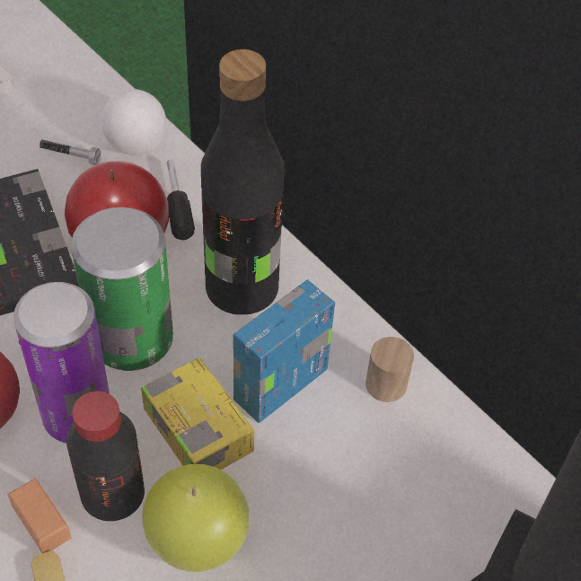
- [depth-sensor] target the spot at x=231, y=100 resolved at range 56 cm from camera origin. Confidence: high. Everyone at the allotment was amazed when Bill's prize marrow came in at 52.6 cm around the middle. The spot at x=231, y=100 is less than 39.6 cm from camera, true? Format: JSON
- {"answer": false}
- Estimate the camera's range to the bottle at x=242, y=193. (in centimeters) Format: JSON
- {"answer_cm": 59.5}
